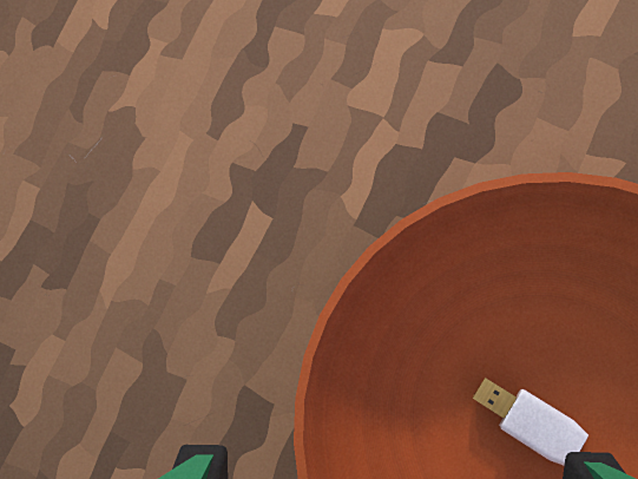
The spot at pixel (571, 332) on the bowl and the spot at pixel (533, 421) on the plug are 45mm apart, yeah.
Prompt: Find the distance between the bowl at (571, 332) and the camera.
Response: 283mm

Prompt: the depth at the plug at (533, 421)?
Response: 266mm

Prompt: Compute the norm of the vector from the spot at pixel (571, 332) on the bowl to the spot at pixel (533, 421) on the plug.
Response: 45mm

